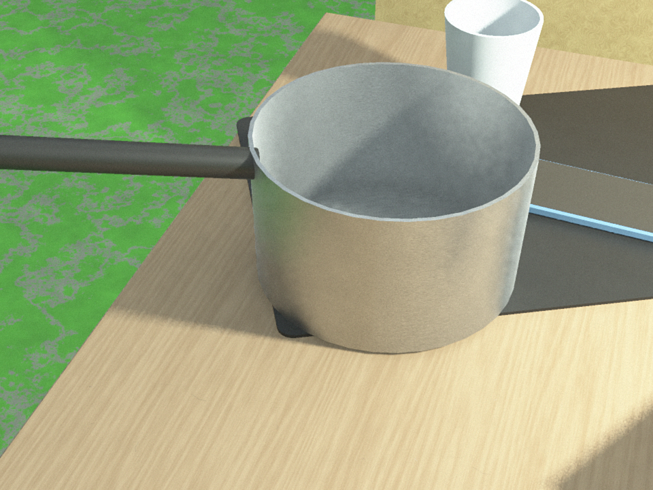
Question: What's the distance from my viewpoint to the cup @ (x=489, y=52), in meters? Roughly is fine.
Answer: It's roughly 0.89 metres from the lens.

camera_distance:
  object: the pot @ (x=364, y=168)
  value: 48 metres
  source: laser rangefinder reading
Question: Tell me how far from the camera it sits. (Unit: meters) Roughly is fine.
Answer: About 0.87 metres, going by the photo. Is 48 metres a typo?

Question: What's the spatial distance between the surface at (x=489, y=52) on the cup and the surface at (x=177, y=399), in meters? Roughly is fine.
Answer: Around 0.39 metres, point to point.

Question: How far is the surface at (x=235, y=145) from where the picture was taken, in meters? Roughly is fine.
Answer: It's 0.94 metres away.

